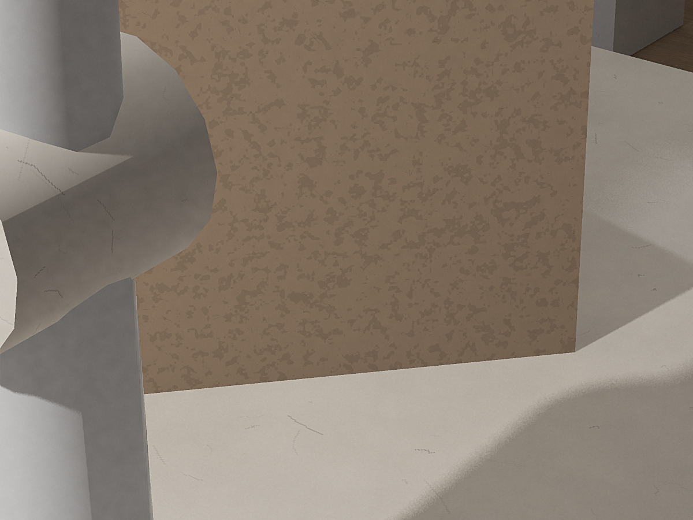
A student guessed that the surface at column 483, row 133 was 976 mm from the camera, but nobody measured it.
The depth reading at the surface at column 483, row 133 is 730 mm.
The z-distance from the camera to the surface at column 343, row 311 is 757 mm.
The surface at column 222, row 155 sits 716 mm from the camera.
